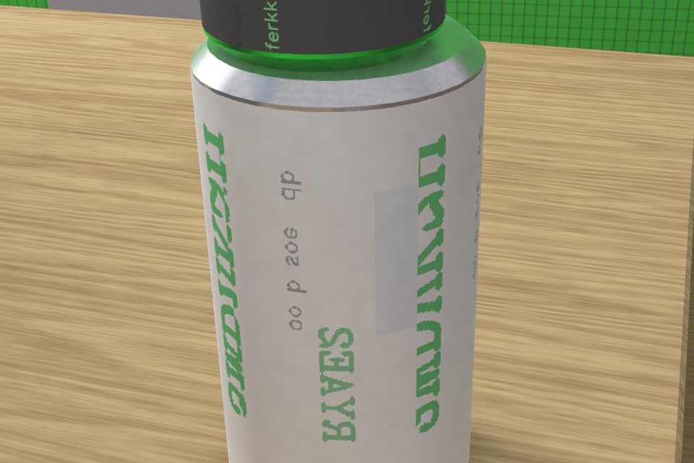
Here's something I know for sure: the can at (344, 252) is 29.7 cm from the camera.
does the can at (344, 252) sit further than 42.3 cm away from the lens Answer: no
